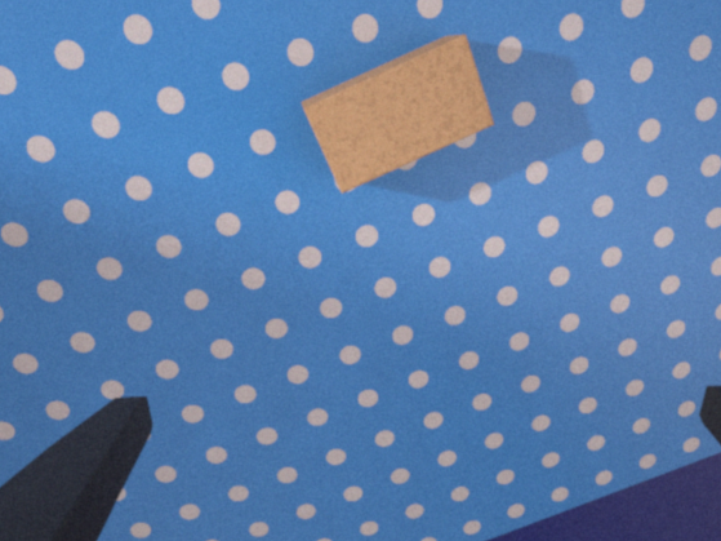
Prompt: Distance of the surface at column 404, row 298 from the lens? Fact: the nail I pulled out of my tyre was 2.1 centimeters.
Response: Maybe 24.8 centimeters.

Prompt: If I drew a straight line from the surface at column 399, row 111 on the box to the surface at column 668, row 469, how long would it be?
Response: Just about 25.6 centimeters.

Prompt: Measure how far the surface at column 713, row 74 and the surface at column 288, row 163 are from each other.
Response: roughly 18 centimeters

